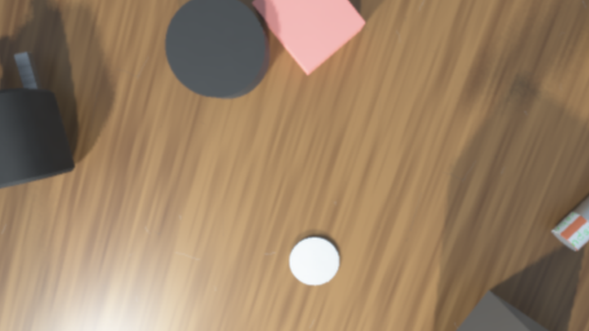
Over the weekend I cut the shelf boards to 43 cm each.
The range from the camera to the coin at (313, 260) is 23 cm.
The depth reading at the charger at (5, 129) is 19 cm.
